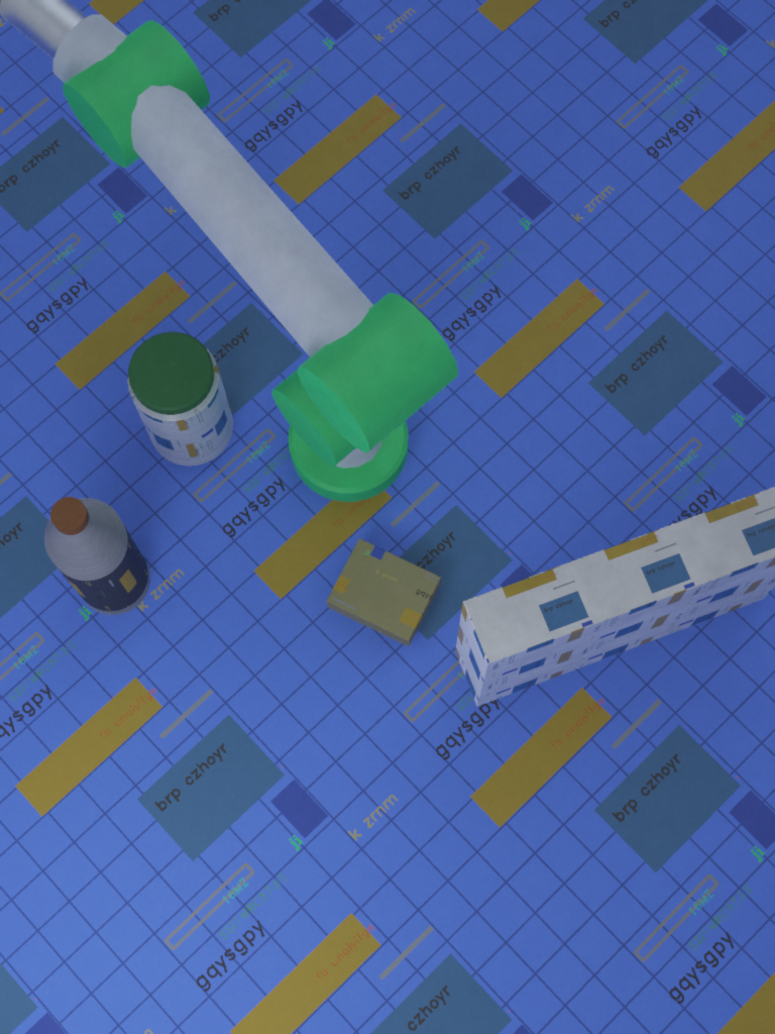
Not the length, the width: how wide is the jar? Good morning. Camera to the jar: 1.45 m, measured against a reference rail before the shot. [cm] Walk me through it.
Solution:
Distance = 145.0 cm (as stated)
Opposite edges: (139, 412), (222, 385)
Size in pixels = √((222 - 139)² + (412 - 385)²) = 87 px
Focal length ≈ 1550 px
Real size = distance · size in pixels / focal length = 145.0 · 87 / 1550 = 8.1 cm
